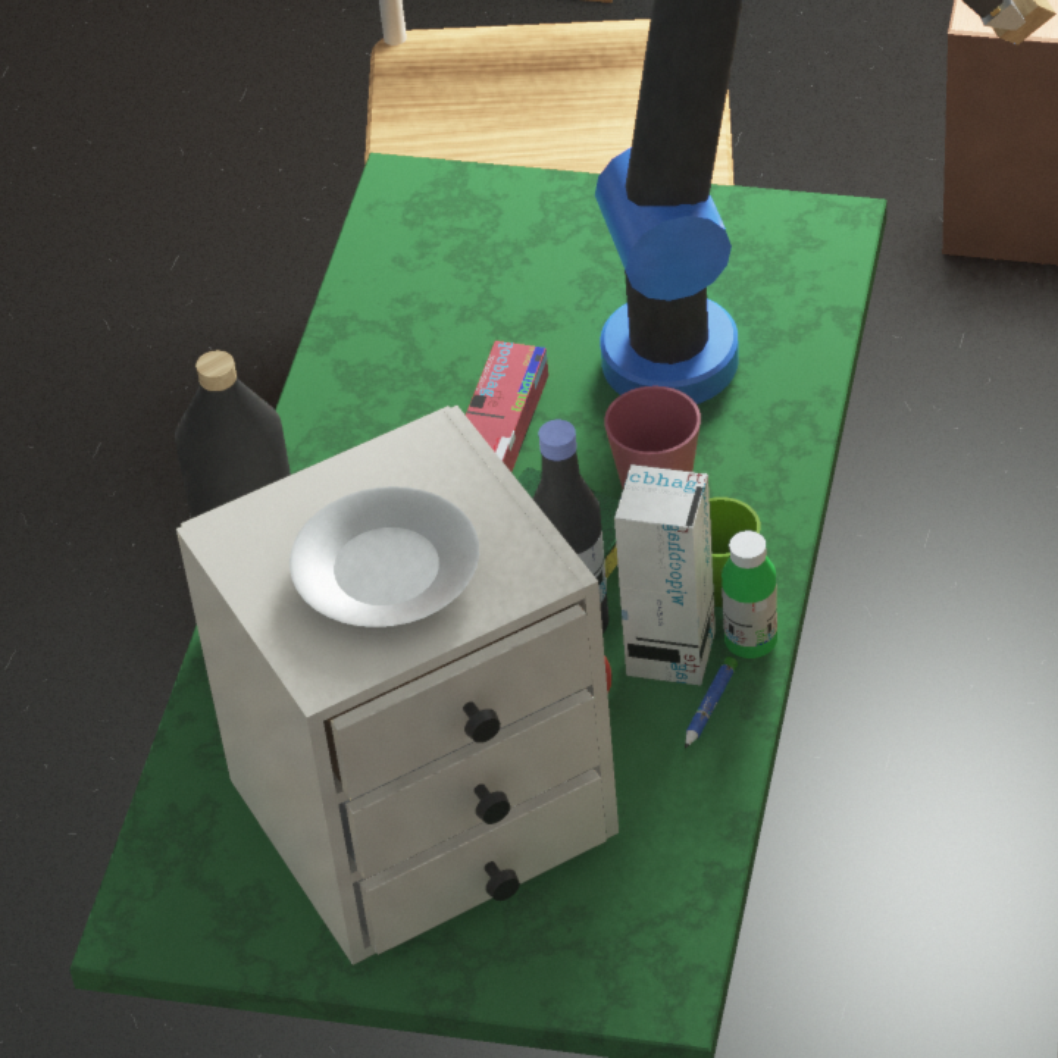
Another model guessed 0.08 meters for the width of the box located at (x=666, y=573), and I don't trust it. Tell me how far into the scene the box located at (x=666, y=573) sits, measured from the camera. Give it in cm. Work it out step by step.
Actual size ~ 7.9 cm
Edge pixels: (618, 576), (711, 572)
Size in pixels = sqrt((711 - 618)**2 + (576 - 572)**2) = 93 px
Focal length ~ 3360 px
Depth = focal length * actual size / size in pixels = 3360 * 7.9 / 93 = 285.4 cm
